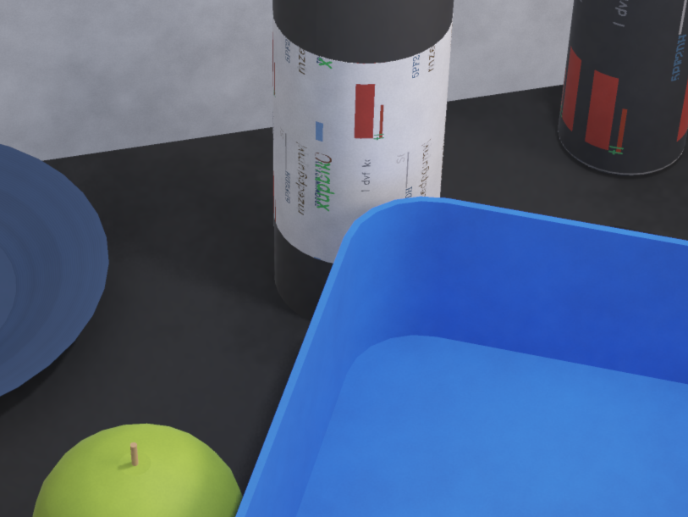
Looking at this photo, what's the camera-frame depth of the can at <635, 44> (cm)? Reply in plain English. 87.9 centimeters from the camera.
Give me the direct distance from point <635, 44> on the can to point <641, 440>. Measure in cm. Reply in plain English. It comes to 19.9 centimeters.
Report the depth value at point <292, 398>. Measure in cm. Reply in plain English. Approximately 70.5 centimeters.
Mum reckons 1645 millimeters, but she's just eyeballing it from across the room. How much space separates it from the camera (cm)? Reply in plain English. I'd say 70.5 centimeters.
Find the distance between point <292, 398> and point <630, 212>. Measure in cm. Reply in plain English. Just about 27.7 centimeters.
